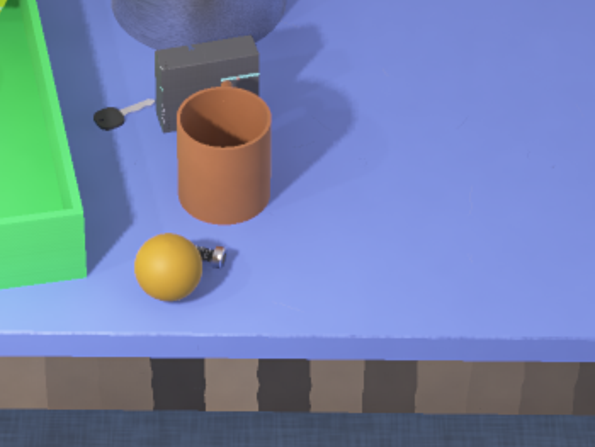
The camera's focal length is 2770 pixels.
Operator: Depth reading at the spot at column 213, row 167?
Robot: 2.33 meters
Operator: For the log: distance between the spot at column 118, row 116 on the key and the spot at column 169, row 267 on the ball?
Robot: 0.25 meters
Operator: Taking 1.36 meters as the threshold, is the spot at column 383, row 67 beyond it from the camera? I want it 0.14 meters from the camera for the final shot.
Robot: yes
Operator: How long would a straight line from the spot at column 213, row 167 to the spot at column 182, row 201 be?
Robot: 0.07 meters
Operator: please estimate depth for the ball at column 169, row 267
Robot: 2.27 meters
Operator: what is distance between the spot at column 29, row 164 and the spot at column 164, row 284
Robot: 0.22 meters
